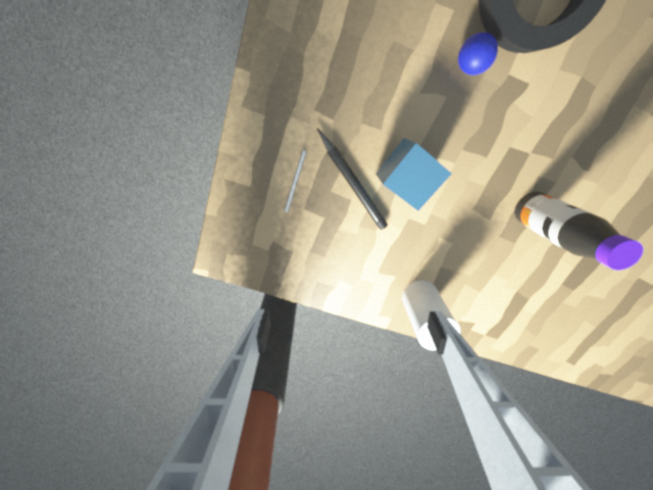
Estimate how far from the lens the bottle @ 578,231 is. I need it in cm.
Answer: 30.2 cm
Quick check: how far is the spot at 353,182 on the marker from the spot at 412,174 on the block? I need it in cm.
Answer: 7.3 cm
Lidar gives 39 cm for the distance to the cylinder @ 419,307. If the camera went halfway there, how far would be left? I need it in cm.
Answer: 19.5 cm
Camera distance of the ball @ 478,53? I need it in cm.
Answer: 28.8 cm
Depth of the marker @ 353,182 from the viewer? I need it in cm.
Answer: 36.1 cm
